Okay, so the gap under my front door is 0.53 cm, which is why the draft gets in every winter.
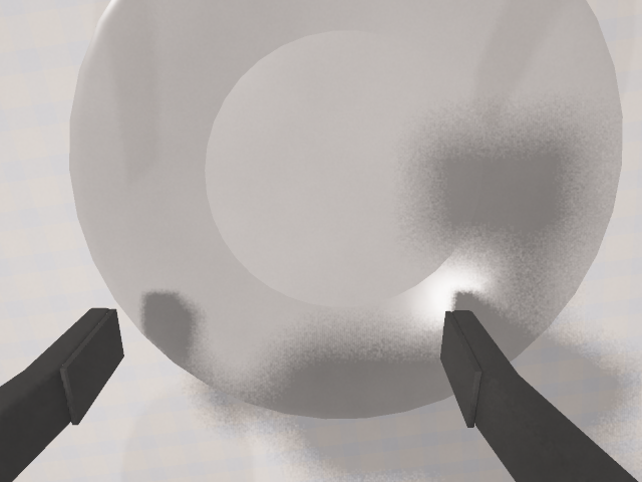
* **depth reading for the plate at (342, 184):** 15 cm
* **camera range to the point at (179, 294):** 15 cm
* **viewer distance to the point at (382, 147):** 14 cm
